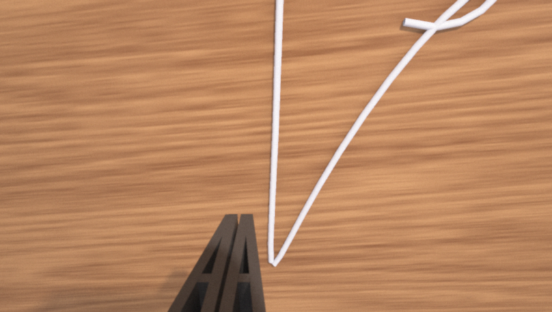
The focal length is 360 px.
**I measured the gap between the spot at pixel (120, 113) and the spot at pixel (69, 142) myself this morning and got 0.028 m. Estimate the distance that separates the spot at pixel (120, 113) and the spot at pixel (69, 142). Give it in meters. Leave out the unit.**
0.028

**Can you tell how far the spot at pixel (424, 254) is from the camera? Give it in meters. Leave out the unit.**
0.173

